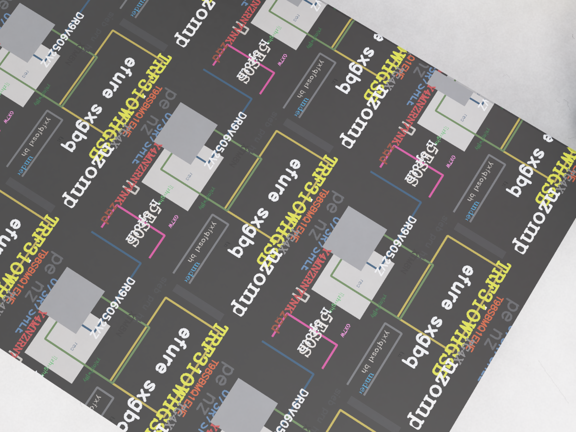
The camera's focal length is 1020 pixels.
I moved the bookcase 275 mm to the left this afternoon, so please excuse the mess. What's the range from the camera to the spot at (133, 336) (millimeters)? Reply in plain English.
Approximately 326 mm.
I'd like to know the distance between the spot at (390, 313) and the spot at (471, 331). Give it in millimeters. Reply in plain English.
It comes to 26 mm.
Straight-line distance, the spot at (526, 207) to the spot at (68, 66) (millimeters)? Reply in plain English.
Looks like 160 mm.
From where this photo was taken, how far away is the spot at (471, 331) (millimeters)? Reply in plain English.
Depth: 327 mm.
